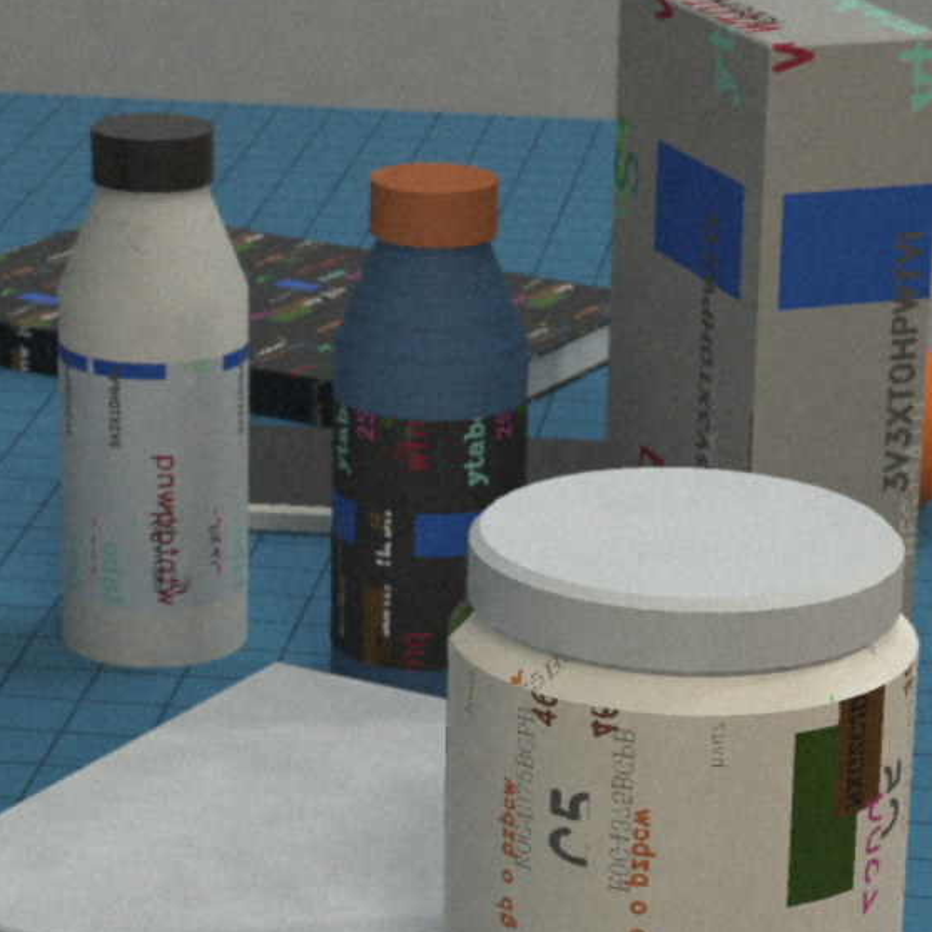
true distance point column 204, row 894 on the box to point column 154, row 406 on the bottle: 19.5 cm
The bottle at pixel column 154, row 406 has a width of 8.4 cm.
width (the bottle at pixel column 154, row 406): 8.4 cm
